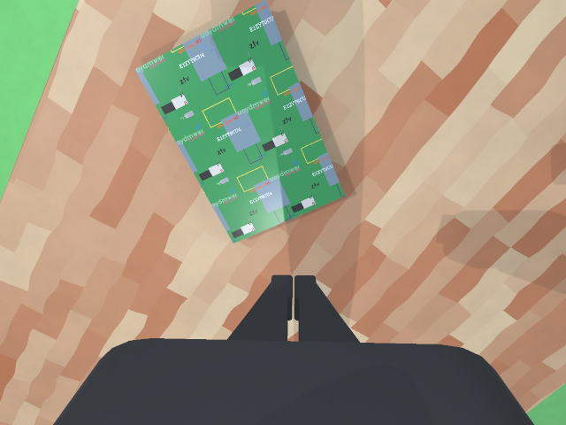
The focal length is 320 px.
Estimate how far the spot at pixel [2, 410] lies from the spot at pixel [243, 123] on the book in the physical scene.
Estimated: 0.516 m.
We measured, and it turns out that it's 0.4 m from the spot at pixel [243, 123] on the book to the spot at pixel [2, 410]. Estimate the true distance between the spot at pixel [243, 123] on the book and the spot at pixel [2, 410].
No need to estimate: it's 0.4 m.
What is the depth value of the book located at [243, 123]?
That's 0.219 m.
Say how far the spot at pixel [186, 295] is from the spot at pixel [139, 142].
It comes to 0.139 m.
